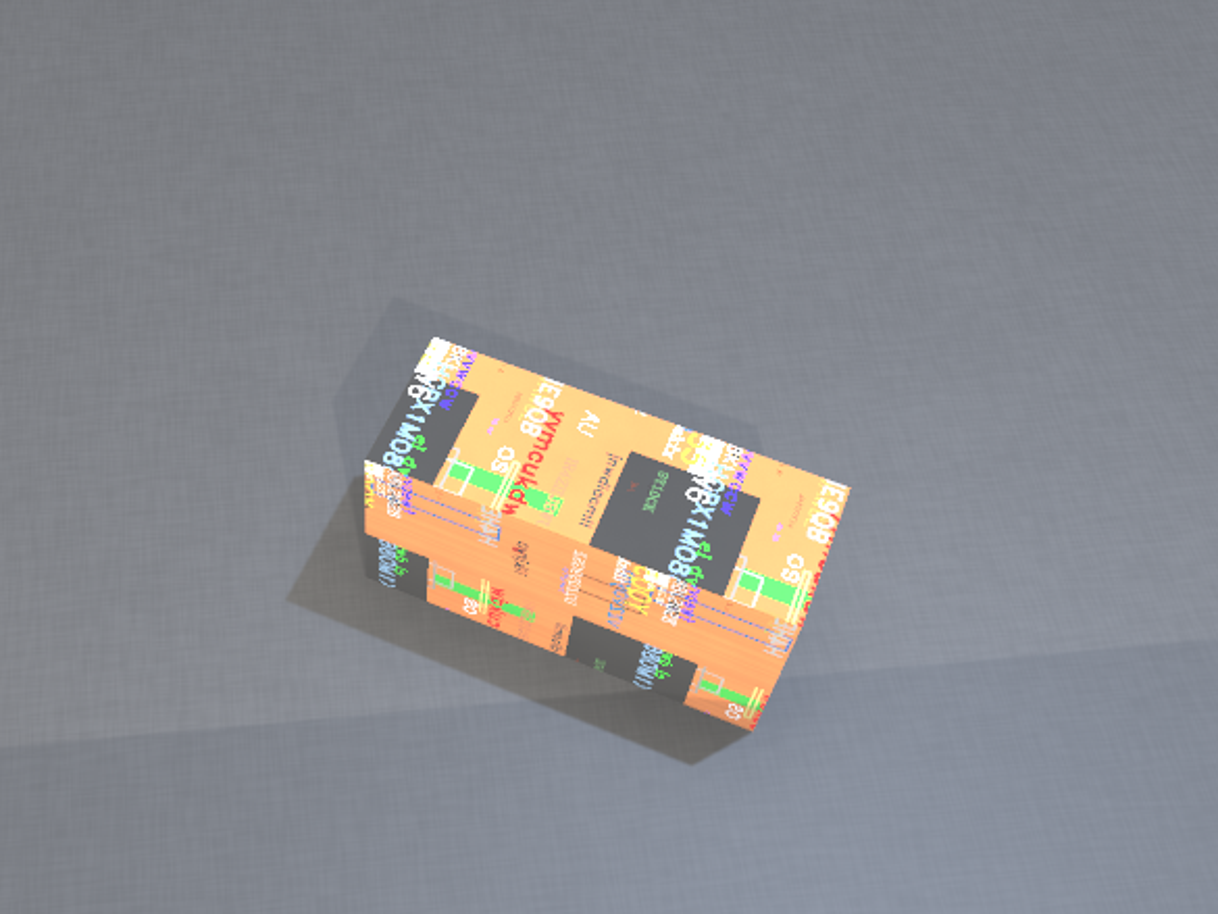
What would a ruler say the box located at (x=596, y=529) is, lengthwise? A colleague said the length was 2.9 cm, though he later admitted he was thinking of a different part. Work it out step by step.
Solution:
Depth ≈ 57.6 cm
Edge pixels: (375, 439), (806, 611)
Apparent size = √((806 - 375)² + (611 - 439)²) = 464 px
Focal length ≈ 1610 px
Physical size = depth × apparent size / focal length = 57.6 × 464 / 1610 = 16.6 cm
